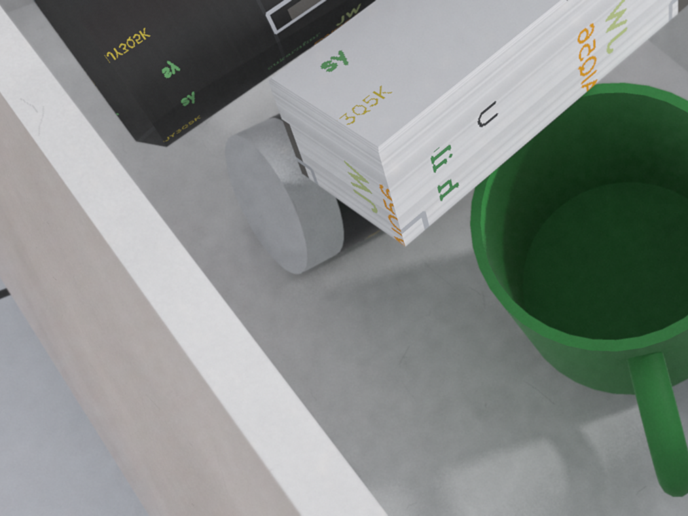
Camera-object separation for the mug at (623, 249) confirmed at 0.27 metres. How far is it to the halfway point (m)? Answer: 0.135
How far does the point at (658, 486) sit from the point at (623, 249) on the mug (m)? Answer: 0.059
